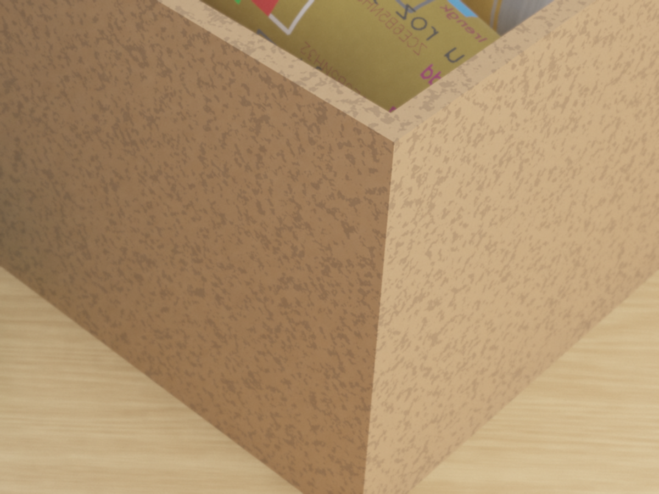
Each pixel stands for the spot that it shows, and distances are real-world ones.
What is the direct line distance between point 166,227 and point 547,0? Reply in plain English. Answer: approx 18.2 cm
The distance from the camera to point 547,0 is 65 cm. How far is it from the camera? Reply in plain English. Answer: It's 65 cm away.
